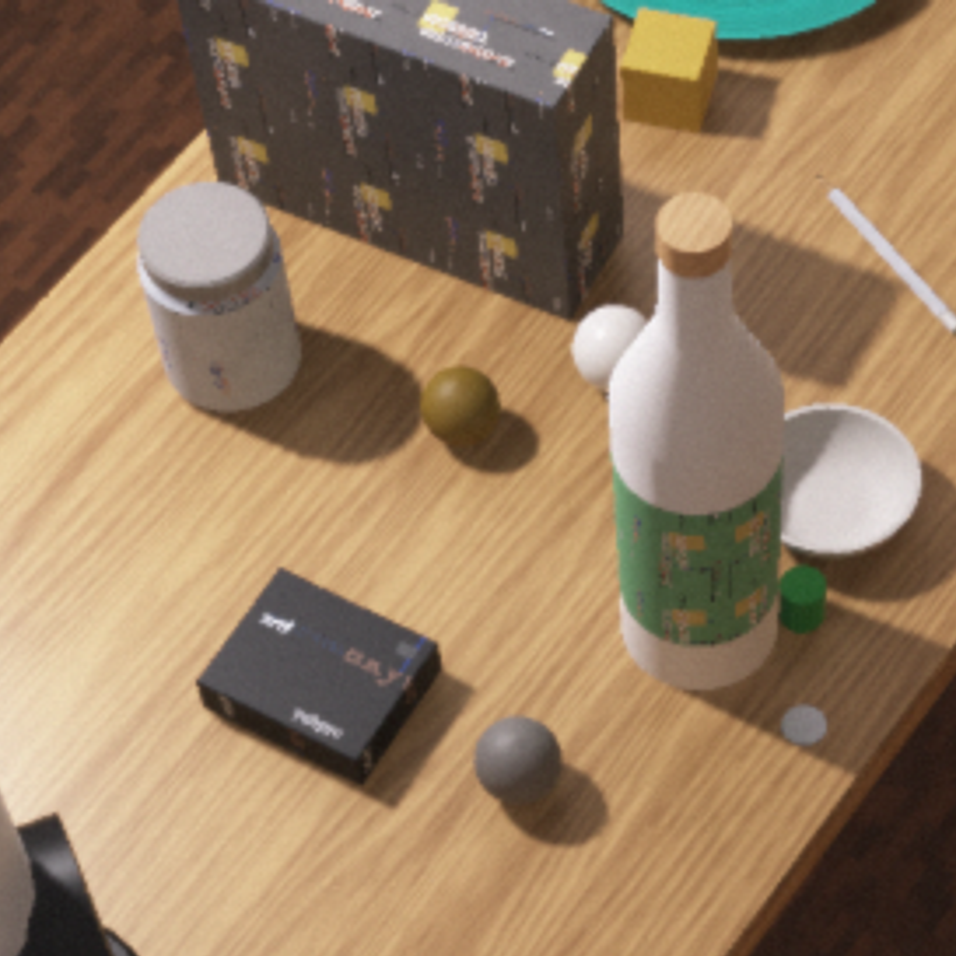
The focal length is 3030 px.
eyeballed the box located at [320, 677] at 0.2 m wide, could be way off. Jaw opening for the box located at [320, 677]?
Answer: 0.09 m.
